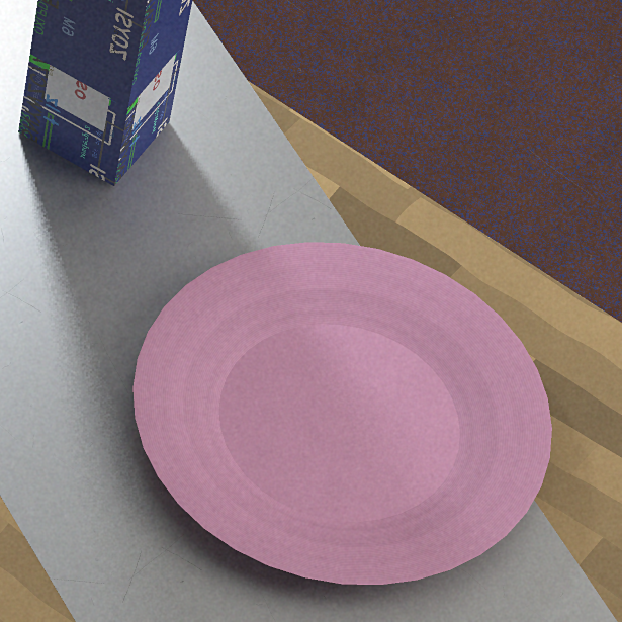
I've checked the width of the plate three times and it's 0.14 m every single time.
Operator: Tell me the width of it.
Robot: Based on your figure, 0.14 m.
